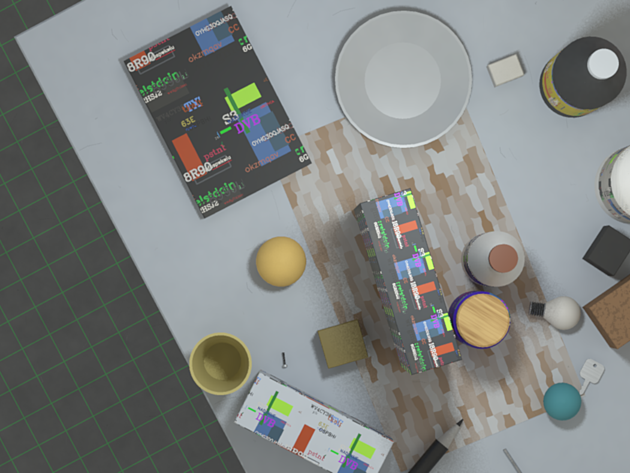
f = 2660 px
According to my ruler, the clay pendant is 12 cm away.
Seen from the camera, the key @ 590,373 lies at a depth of 301 cm.
